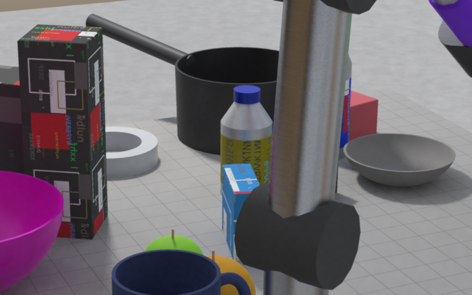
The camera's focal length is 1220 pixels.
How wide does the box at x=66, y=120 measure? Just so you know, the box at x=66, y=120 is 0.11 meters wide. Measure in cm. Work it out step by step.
Actual size ≈ 11.0 cm (as stated)
There's nothing to calculate: the width is 11.0 cm.
